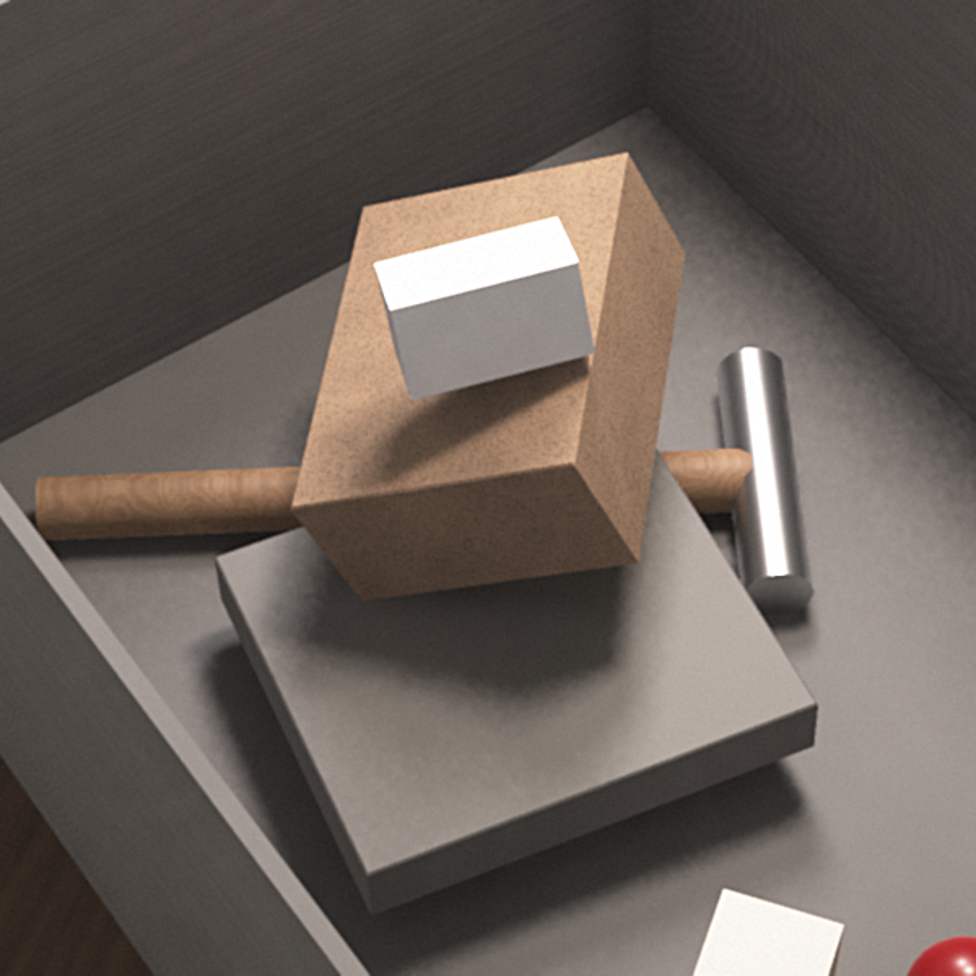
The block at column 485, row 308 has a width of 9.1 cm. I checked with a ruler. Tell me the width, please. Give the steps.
Real size ≈ 9.1 cm (your figure)
There's nothing to calculate: the width is 9.1 cm.
